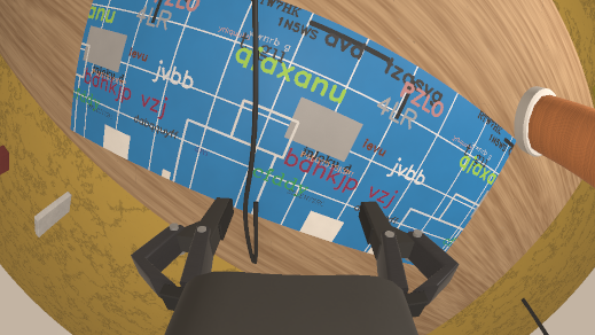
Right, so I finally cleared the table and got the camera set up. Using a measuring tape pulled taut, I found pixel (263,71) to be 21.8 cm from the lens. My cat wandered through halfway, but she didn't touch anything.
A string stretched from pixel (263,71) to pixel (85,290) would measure 248.9 cm.
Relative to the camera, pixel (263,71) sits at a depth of 21.8 cm.
